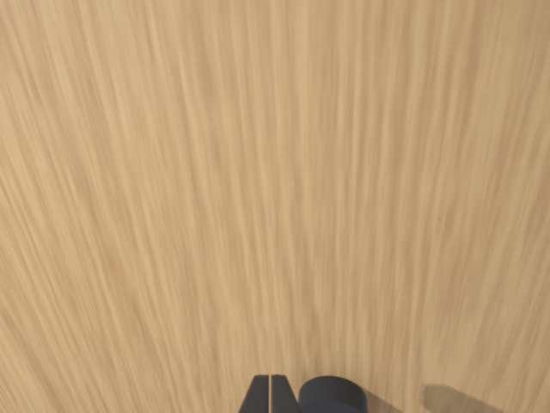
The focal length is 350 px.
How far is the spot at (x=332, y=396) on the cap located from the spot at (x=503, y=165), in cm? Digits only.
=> 10.1
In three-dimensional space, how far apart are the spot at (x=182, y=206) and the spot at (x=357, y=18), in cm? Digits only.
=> 7.7
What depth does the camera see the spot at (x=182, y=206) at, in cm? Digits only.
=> 12.1
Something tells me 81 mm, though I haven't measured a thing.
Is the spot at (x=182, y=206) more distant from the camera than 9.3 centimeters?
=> Yep
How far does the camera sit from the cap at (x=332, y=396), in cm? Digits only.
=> 13.5
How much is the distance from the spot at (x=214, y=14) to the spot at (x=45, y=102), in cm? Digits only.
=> 6.3
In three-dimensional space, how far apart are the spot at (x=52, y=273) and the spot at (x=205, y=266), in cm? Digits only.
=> 6.7
